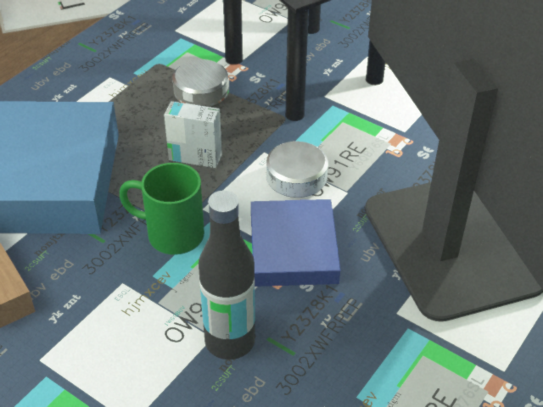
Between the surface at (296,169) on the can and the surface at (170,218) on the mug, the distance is 20.5 cm.
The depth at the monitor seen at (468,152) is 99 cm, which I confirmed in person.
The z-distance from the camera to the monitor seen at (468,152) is 99 cm.
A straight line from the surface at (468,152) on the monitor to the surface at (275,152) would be 32 cm long.
